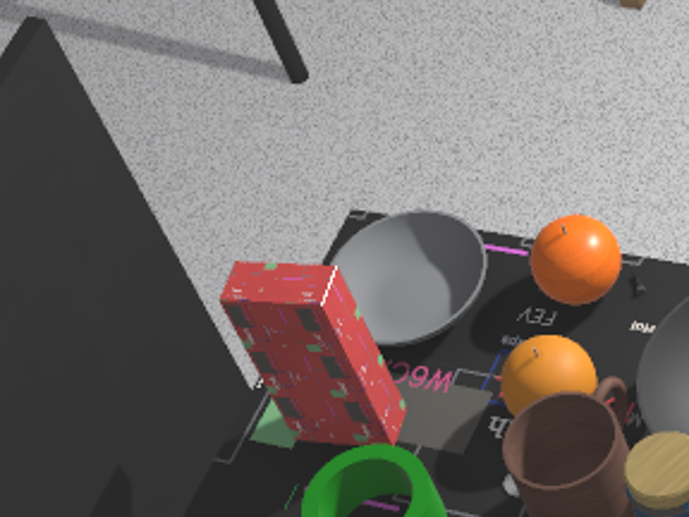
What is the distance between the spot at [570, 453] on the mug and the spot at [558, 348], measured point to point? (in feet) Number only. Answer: 0.3
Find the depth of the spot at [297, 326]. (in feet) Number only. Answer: 6.8
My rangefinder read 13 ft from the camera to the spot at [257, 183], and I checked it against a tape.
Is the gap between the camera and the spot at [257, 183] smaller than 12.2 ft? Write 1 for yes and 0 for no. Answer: 0
